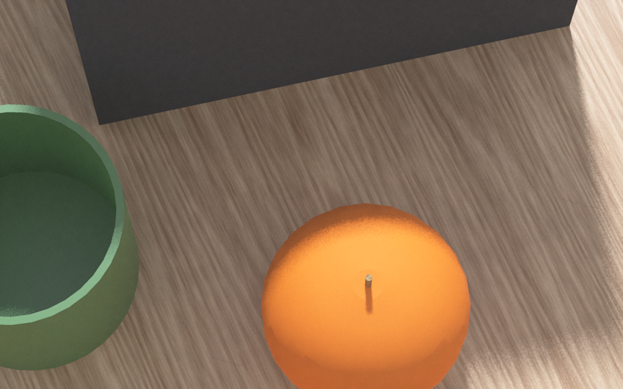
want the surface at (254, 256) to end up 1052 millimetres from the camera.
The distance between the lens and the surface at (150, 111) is 947 millimetres.
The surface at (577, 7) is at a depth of 965 millimetres.
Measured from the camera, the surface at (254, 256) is 934 millimetres away.
